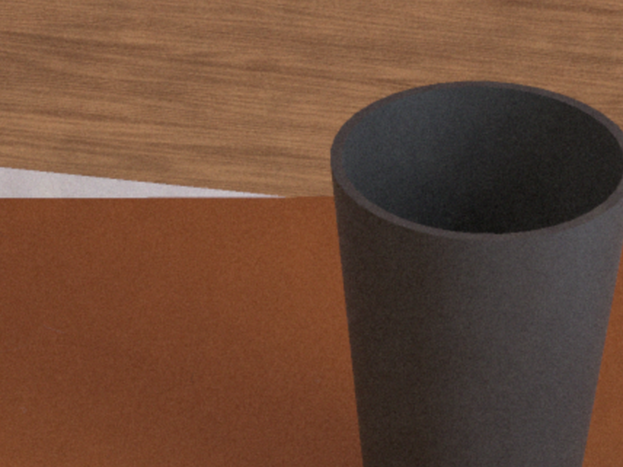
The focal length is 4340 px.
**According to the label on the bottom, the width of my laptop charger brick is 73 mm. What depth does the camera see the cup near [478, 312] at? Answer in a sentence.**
It's 1066 mm away.

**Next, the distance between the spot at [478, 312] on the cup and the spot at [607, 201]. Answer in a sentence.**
It's about 42 mm.

